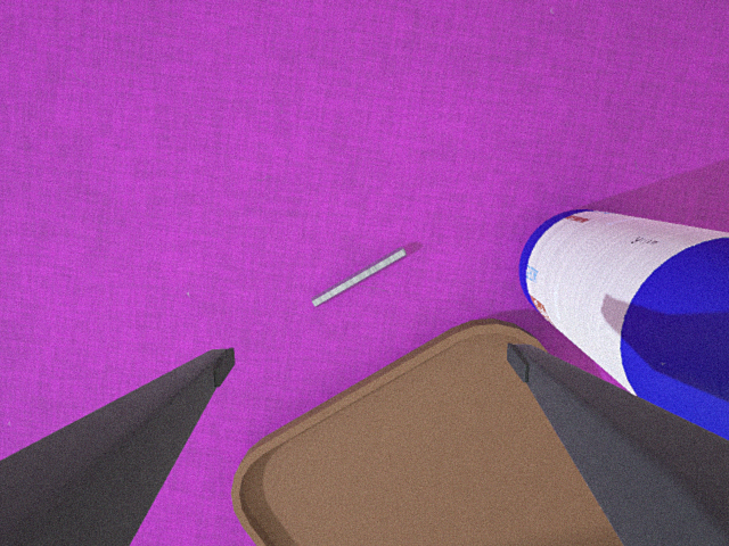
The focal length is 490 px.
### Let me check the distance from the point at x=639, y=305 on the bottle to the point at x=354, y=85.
Approx. 16.9 centimeters.

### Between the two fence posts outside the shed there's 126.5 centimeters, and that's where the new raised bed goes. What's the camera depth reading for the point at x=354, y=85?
Approx. 24.7 centimeters.

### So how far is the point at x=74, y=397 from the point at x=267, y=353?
Approx. 11.7 centimeters.

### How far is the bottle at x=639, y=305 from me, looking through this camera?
Approx. 14.5 centimeters.

